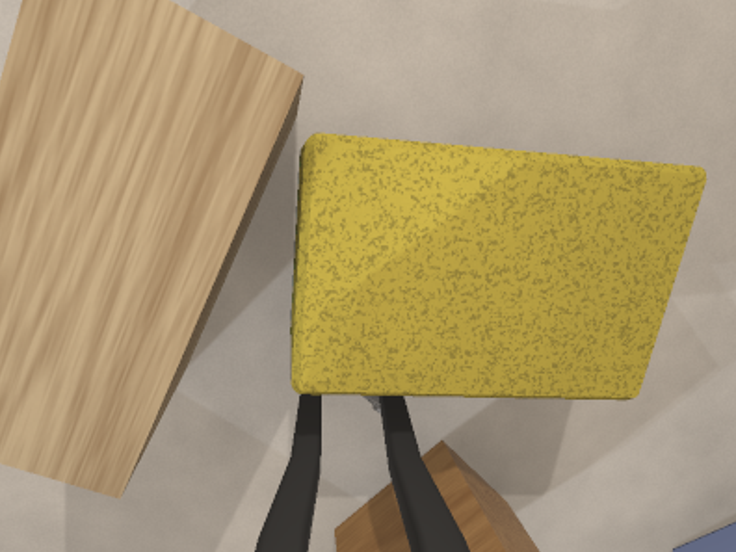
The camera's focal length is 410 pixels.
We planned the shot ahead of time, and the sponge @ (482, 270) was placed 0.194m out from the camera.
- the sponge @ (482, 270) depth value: 0.194m
